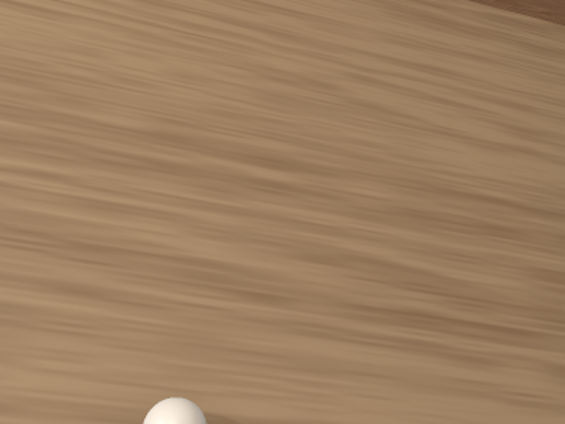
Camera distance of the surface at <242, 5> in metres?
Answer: approx. 0.361 metres
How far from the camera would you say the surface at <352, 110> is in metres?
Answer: approx. 0.342 metres
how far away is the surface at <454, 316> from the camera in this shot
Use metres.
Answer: approx. 0.288 metres
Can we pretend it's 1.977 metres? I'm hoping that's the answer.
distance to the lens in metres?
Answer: approx. 0.288 metres
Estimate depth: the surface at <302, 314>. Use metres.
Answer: approx. 0.264 metres
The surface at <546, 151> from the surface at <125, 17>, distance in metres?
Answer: approx. 0.309 metres
